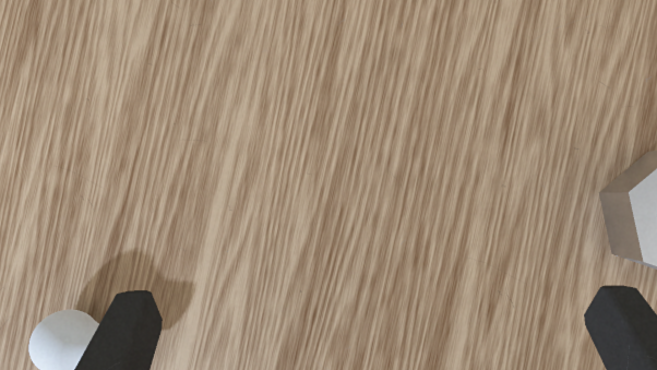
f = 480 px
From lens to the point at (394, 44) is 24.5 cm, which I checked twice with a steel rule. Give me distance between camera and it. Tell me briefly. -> You said it's 24.5 cm.
